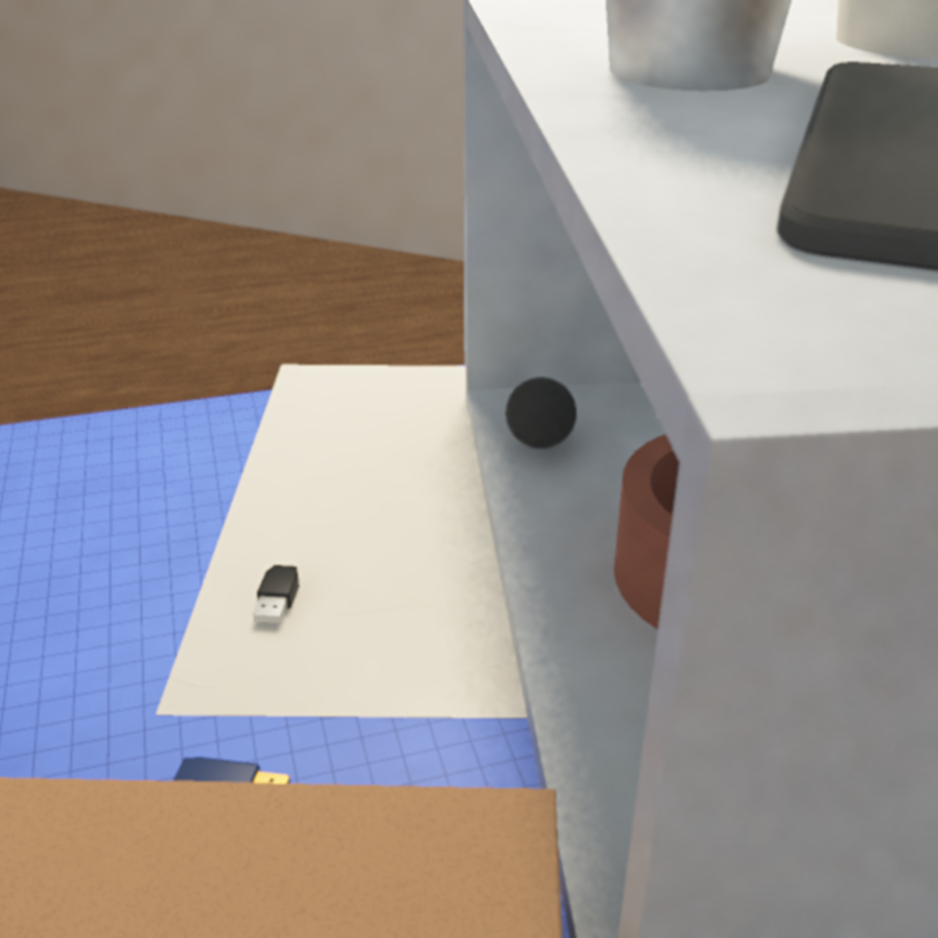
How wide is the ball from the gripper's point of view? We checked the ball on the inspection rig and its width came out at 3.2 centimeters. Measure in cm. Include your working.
Physical size ≈ 3.2 cm (as stated)
No estimate is needed, so the answer is 3.2 cm.
